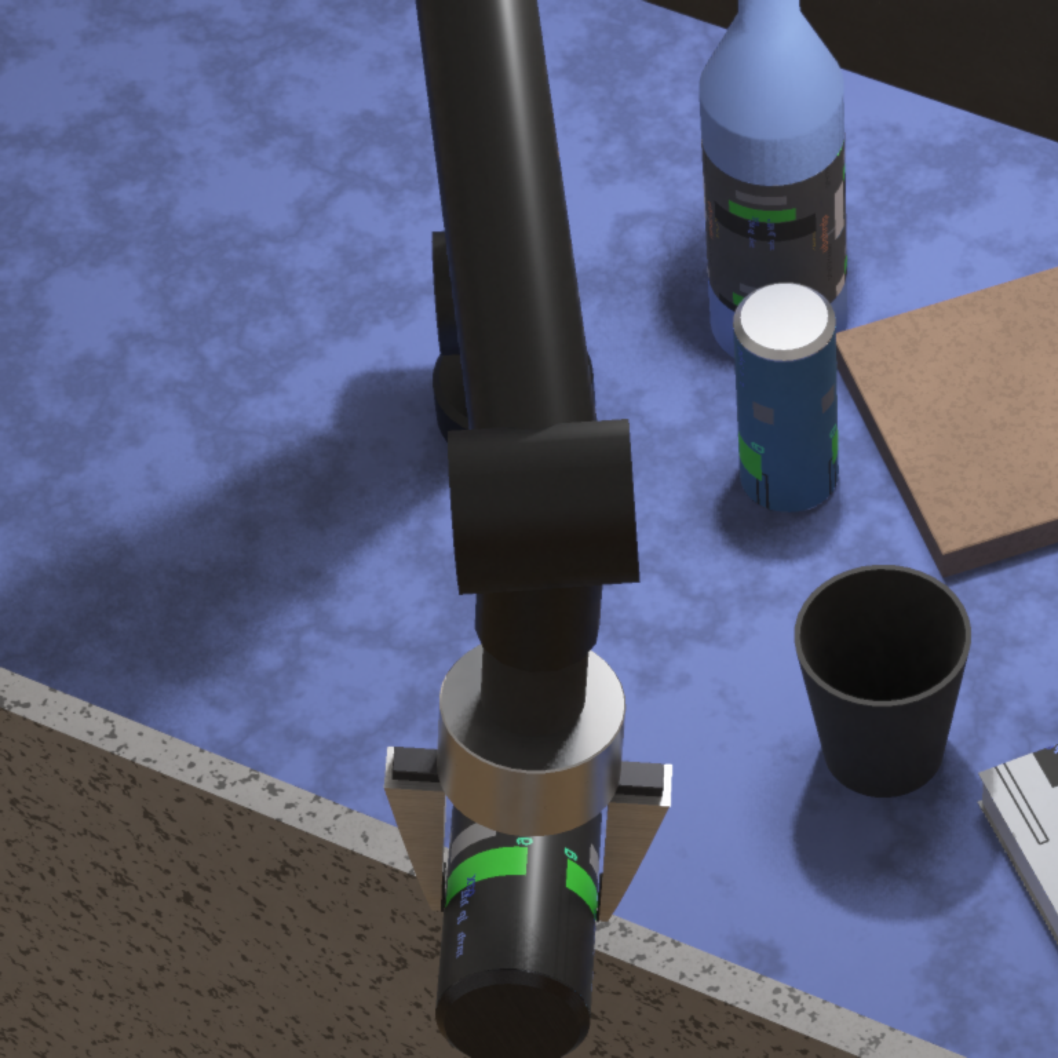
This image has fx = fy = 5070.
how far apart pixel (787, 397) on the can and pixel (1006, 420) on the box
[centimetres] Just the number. 15
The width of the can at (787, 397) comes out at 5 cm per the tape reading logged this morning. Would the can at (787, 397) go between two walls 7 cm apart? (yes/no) Yes.
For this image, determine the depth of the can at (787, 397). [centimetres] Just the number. 253
